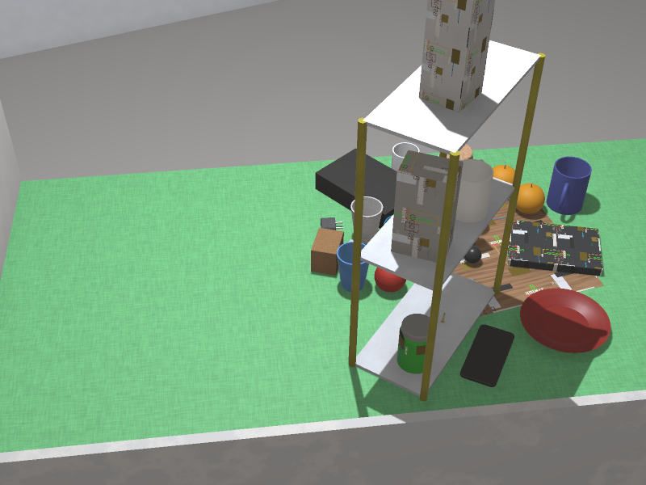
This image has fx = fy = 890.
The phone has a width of 0.07m.
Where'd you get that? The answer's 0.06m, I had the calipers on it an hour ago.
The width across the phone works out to 0.06m.
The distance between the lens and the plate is 1.54m.
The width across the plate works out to 0.15m.
